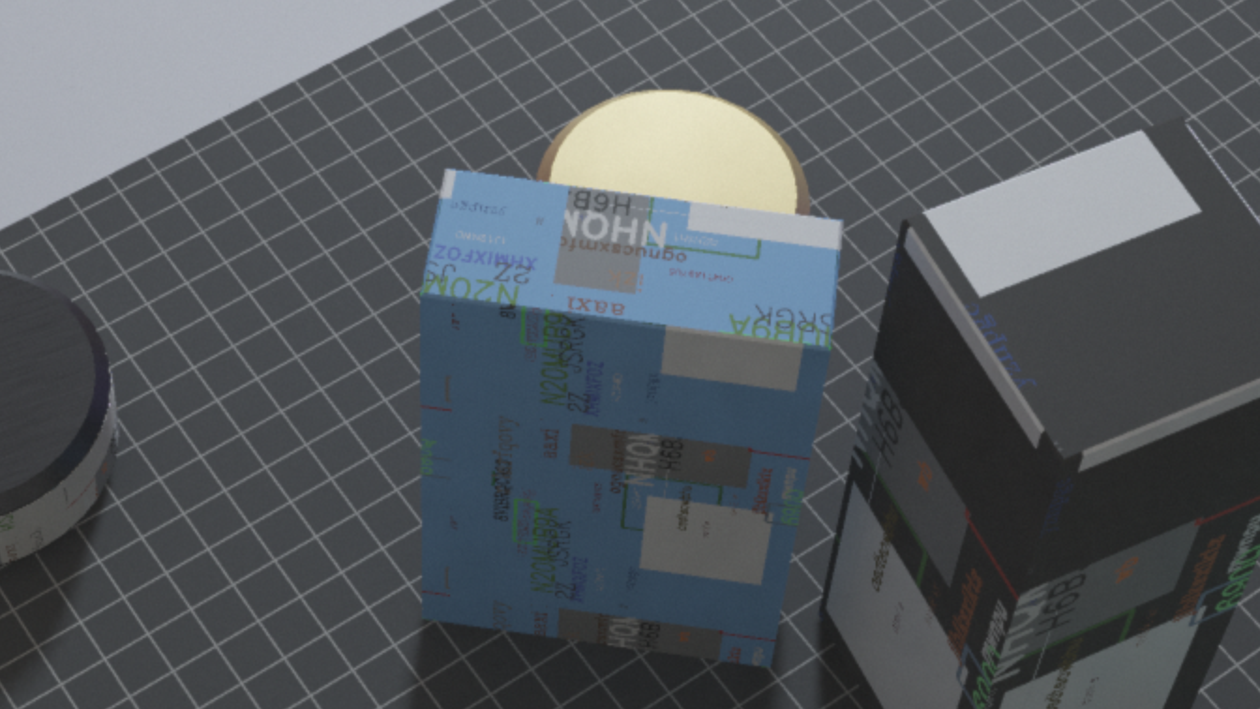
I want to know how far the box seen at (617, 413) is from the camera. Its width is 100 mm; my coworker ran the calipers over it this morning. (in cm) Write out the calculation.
Physical span = 10.0 cm (your figure)
Opposite edges: (420, 393), (813, 444)
Span in pixels = sqrt((813 - 420)**2 + (444 - 393)**2) = 396 px
Focal length ~ 2910 px
Distance = focal length * physical span / span in pixels = 2910 * 10.0 / 396 = 73.5 cm
